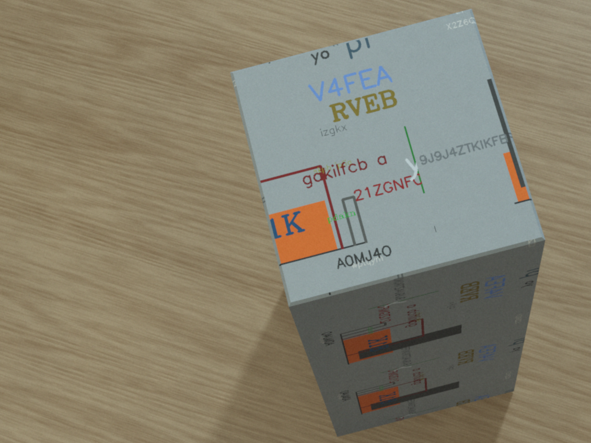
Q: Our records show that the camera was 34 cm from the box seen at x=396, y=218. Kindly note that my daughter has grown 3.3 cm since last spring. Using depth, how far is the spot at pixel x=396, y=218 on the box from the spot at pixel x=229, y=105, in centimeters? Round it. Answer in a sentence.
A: In the real scene, the spot at pixel x=396, y=218 on the box and the spot at pixel x=229, y=105 are separated by 20 cm, point to point.
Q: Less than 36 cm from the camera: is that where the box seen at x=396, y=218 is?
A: yep
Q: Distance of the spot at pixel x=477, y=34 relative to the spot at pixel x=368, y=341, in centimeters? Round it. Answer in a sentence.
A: Going straight from the spot at pixel x=368, y=341 to the spot at pixel x=477, y=34 covers 8 cm.
